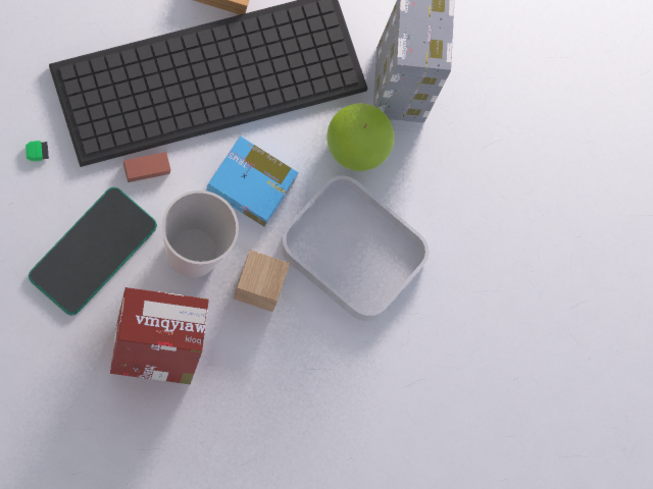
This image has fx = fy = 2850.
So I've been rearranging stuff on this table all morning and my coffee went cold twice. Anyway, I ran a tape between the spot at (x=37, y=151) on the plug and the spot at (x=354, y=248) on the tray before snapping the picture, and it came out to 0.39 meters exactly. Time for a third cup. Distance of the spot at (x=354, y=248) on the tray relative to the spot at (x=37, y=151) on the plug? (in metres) 0.39 meters.
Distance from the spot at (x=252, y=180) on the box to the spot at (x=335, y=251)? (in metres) 0.13 meters.
